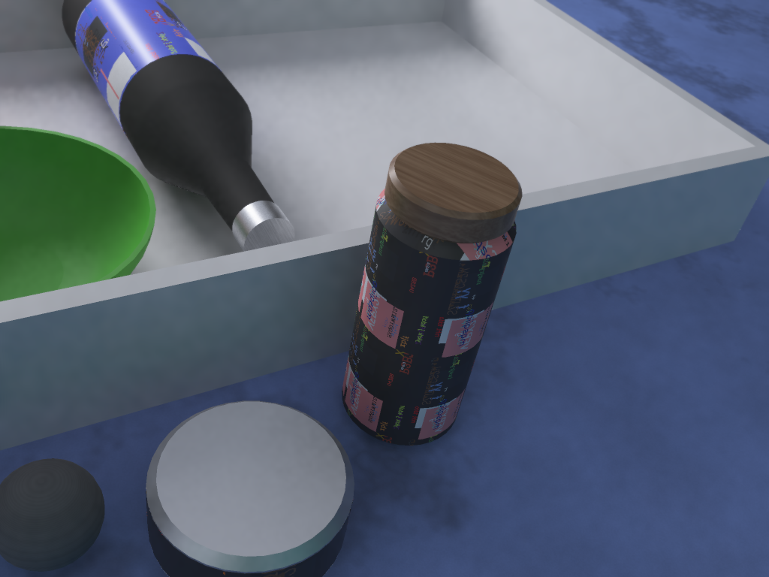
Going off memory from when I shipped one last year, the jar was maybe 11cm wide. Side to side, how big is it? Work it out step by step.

Depth ~ 35.2 cm
Endpoints: (363, 273), (489, 314)
Apparent size = sqrt((489 - 363)**2 + (314 - 273)**2) = 133 px
Focal length ~ 810 px
True size = depth * apparent size / focal length = 35.2 * 133 / 810 = 5.8 cm
